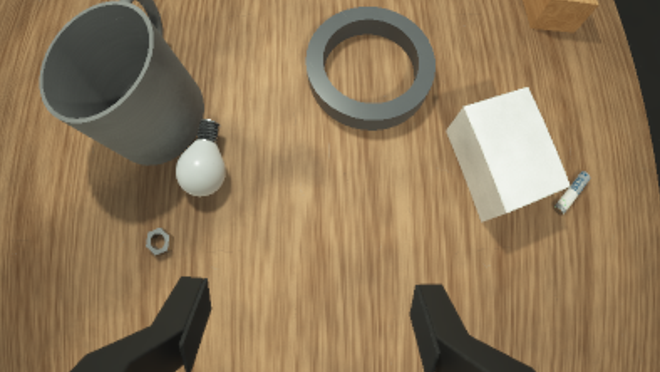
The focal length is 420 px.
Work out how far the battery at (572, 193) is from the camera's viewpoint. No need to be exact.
Around 31 cm
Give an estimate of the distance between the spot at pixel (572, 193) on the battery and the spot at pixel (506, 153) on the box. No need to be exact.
Around 9 cm
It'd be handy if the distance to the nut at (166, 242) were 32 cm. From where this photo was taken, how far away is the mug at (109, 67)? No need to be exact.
Around 31 cm
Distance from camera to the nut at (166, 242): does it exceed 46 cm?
No
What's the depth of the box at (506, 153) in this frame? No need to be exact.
Around 27 cm
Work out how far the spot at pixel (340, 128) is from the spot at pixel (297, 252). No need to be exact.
Around 10 cm
